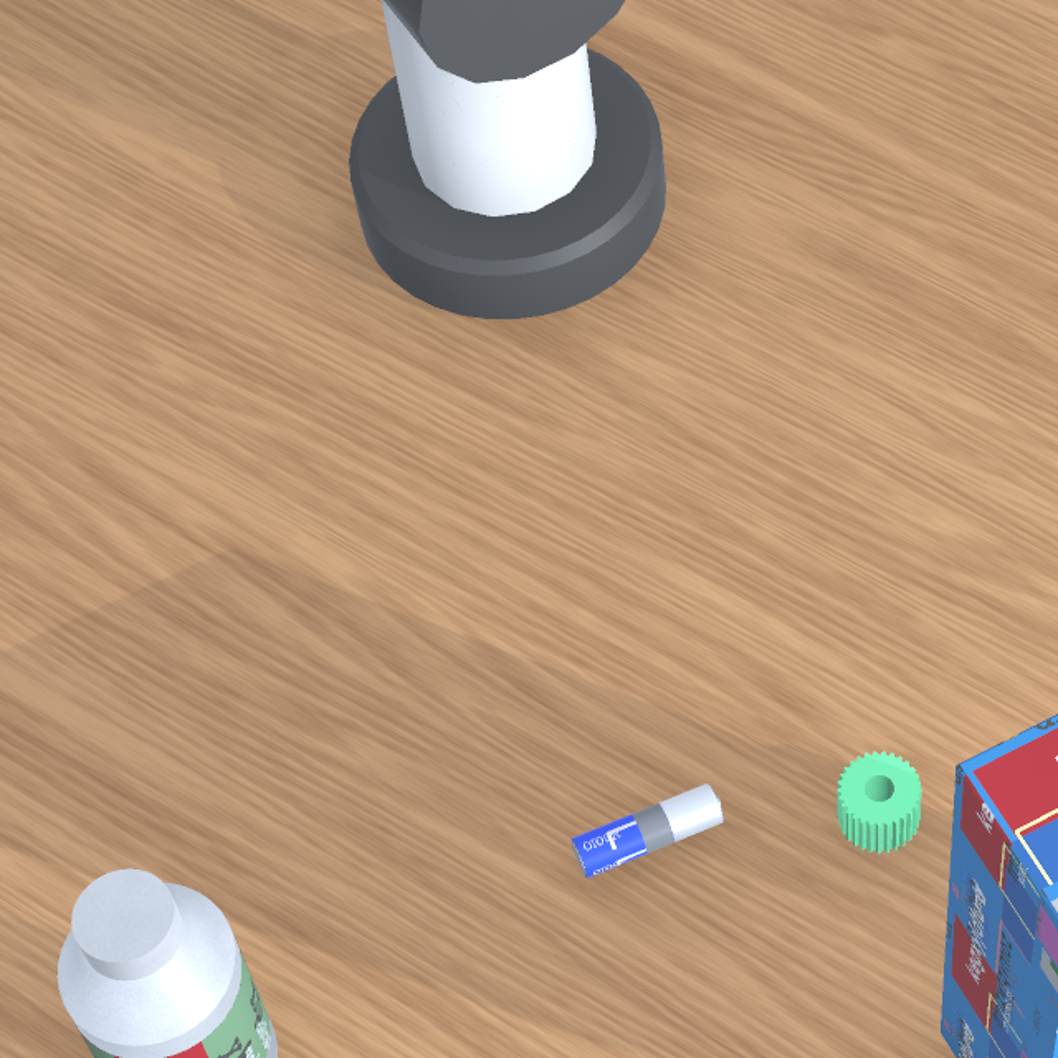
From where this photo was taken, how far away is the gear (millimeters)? Approx. 968 millimetres
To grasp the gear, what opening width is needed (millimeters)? Approx. 27 millimetres
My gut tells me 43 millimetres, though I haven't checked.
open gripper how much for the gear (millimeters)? Approx. 27 millimetres
